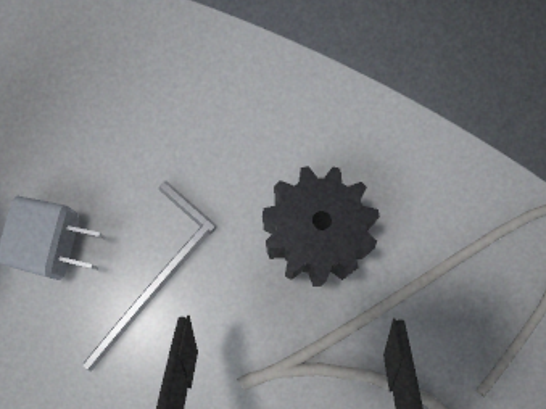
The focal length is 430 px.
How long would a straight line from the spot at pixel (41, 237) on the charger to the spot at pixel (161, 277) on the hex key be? Just about 0.052 metres.
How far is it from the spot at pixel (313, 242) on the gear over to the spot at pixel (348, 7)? It comes to 1.129 metres.
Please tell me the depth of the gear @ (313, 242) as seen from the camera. The gear @ (313, 242) sits about 0.147 metres away.
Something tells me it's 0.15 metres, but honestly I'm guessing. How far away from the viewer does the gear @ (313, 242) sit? The gear @ (313, 242) sits about 0.147 metres away.
